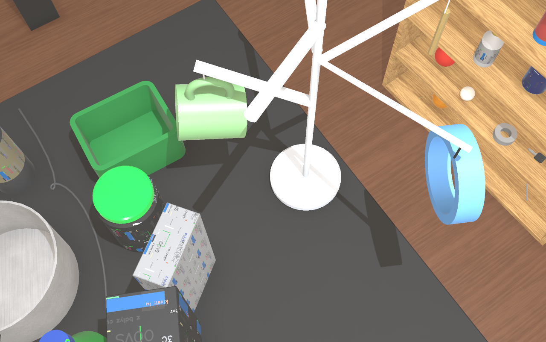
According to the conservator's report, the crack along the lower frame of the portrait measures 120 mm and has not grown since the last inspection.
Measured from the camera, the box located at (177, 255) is 629 mm away.
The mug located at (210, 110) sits 698 mm from the camera.
